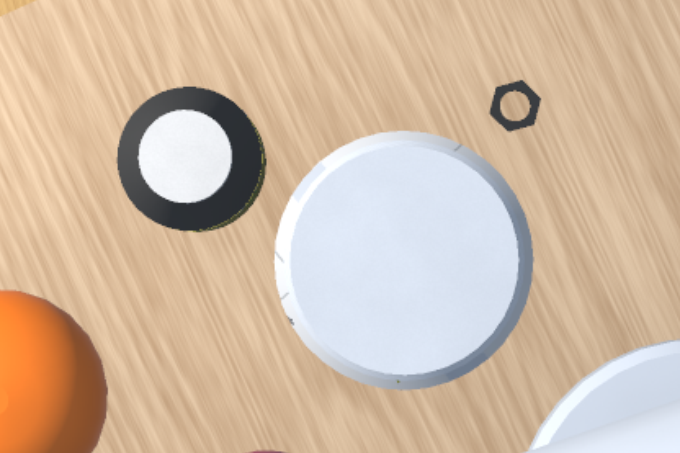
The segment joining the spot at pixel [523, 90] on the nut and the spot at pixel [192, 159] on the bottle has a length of 0.2 m.
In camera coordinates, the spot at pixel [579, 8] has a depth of 2 m.
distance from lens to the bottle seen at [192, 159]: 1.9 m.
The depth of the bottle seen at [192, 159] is 1.9 m.
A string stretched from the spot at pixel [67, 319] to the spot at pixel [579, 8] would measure 0.2 m.
